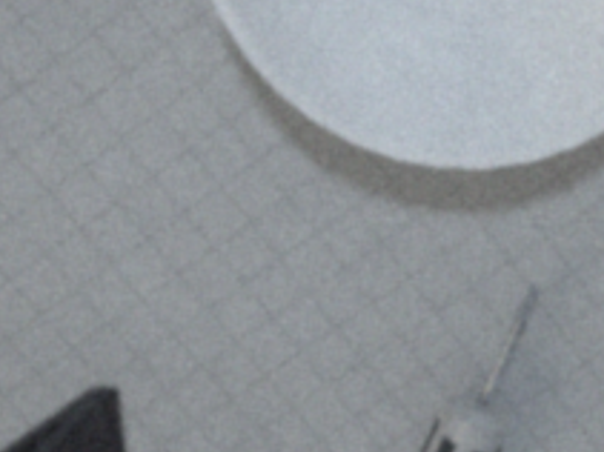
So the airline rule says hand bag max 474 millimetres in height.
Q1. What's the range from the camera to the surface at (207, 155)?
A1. 296 millimetres

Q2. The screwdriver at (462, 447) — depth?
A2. 291 millimetres

